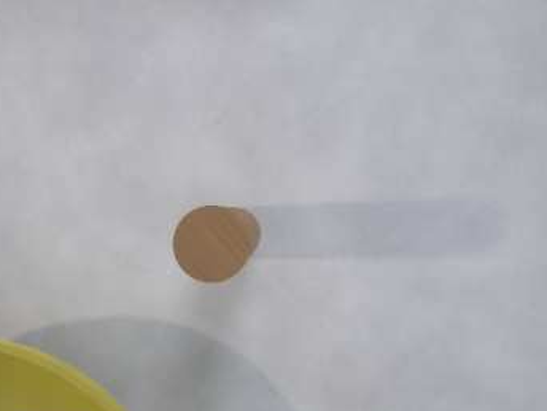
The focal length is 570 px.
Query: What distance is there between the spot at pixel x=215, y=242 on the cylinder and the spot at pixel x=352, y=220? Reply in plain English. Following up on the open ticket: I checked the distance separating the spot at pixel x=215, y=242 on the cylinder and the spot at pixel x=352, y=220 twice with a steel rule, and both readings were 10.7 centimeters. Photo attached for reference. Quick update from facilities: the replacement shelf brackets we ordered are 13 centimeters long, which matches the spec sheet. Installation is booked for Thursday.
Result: The answer is 10.7 centimeters.
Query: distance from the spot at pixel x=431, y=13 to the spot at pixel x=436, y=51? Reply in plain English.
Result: 1.8 centimeters
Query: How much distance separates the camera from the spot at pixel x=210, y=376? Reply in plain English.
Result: 27.8 centimeters.
